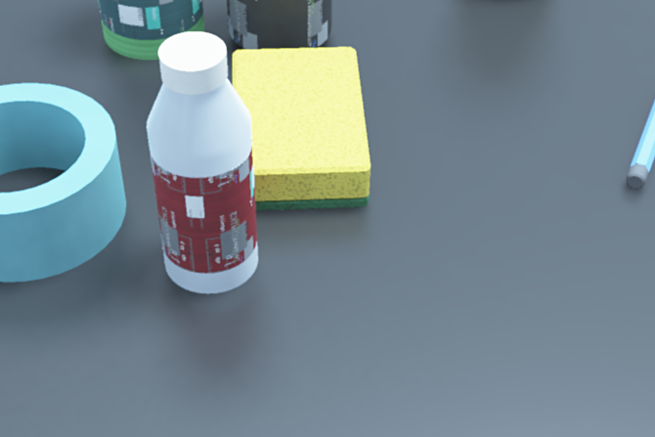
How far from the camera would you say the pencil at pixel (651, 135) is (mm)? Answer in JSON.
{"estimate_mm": 667}
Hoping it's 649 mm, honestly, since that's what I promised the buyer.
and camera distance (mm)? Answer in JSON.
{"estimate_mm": 667}
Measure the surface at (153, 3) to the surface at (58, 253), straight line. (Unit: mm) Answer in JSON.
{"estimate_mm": 196}
